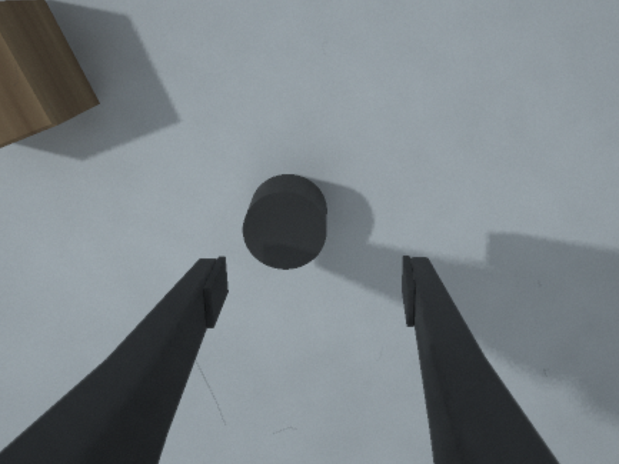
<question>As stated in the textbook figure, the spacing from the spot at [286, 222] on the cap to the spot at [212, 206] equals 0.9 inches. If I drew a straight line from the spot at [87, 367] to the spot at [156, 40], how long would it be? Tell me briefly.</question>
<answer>Straight line: 3.3 inches.</answer>
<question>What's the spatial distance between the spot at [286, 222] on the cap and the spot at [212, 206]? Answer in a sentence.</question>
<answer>It comes to 0.9 inches.</answer>
